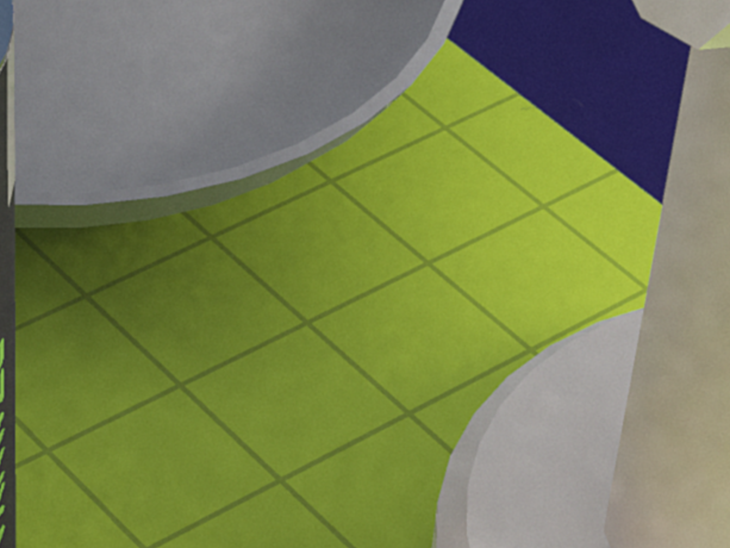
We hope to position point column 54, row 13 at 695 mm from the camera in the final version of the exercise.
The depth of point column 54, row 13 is 579 mm.
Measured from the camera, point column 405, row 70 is 530 mm away.
